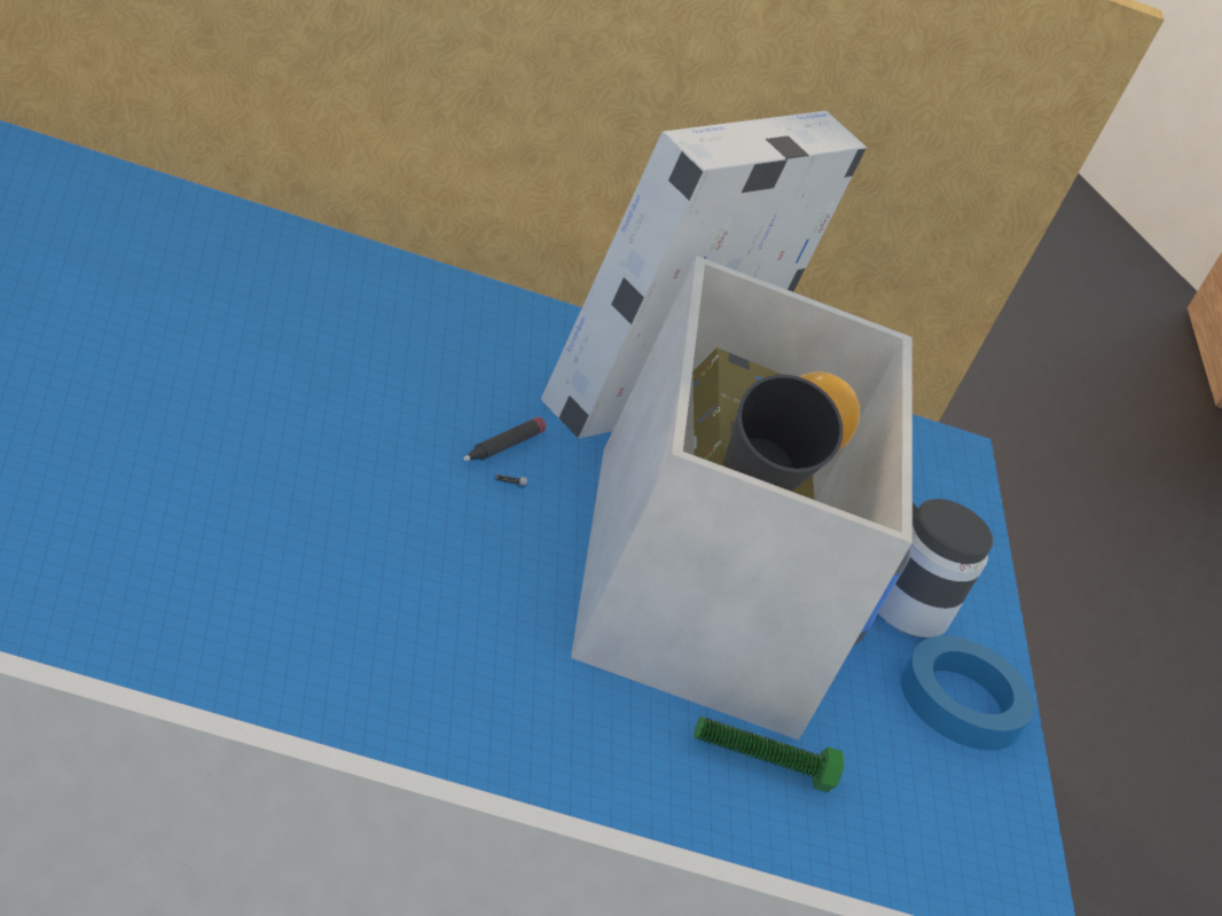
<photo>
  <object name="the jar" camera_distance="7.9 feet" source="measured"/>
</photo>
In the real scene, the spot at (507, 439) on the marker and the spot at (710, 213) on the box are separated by 0.9 feet, point to point.
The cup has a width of 0.3 feet.
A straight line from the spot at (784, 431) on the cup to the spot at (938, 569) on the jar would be 0.7 feet long.
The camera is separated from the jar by 7.9 feet.
